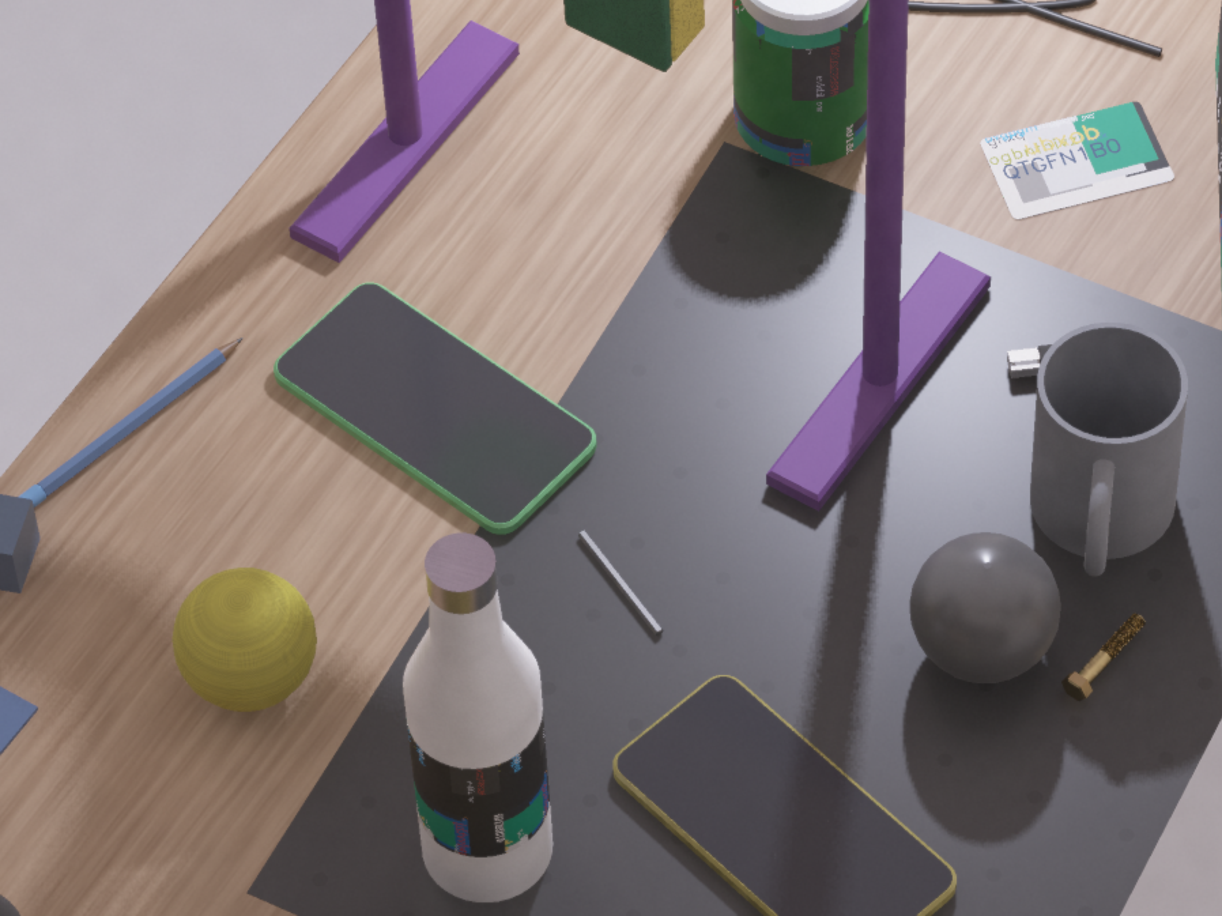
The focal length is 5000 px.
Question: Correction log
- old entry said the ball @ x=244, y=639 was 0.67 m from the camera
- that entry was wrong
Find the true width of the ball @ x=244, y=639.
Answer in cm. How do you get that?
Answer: Depth ~ 230.3 cm
Endpoints: (173, 639), (316, 639)
Size in the image = 316 - 173 = 143 px
Physical size = depth * size in the image / focal length = 230.3 * 143 / 5000 = 6.6 cm
